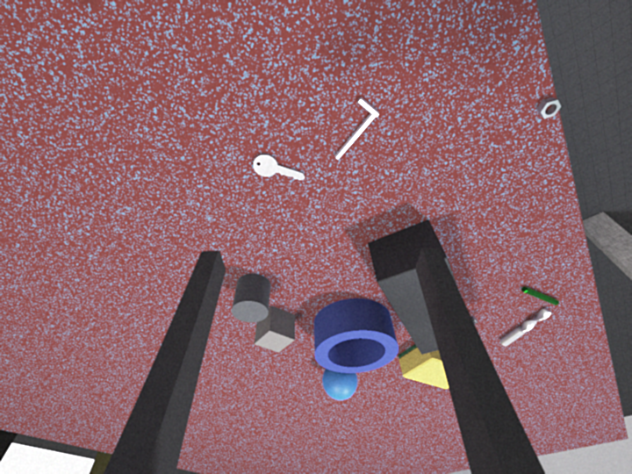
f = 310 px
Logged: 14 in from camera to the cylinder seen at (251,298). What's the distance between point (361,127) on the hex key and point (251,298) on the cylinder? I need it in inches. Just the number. 8.5
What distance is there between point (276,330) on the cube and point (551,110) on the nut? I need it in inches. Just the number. 14.3
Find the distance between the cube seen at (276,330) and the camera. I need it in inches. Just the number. 15.9
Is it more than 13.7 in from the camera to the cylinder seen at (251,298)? Yes.
